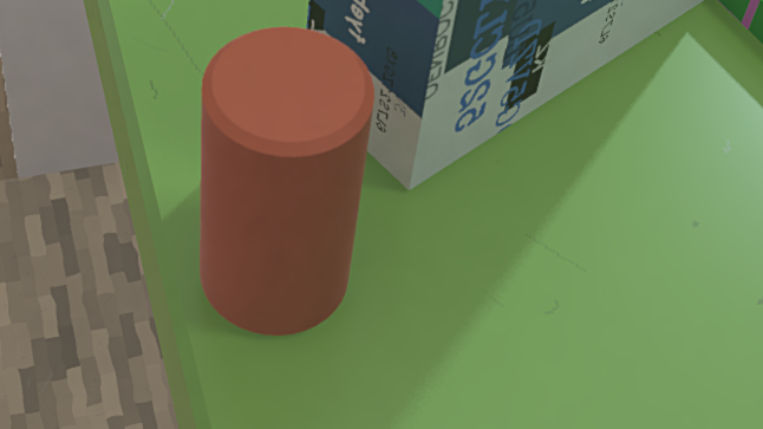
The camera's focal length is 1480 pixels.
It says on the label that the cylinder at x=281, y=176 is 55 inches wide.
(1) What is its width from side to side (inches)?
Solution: It looks closer to 0.9 inches, so I'd double-check that 55 inches.
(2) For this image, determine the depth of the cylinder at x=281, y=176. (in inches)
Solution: 8 inches
